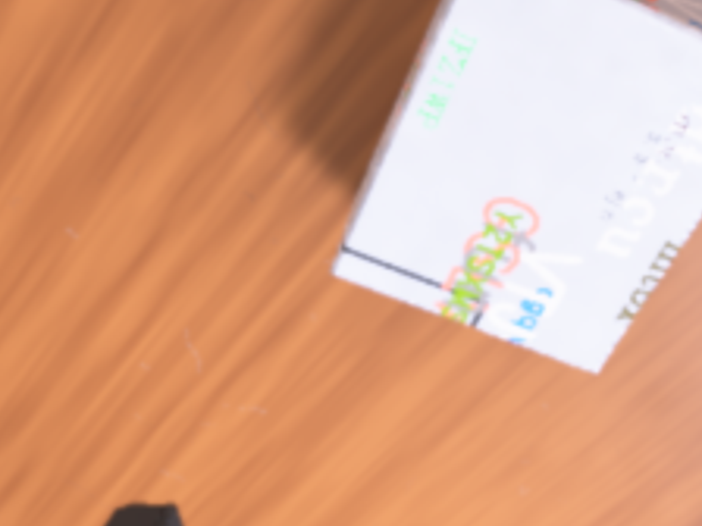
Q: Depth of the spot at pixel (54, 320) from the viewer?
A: 9.7 inches
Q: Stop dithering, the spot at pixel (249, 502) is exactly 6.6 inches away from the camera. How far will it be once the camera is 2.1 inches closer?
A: 4.5 inches
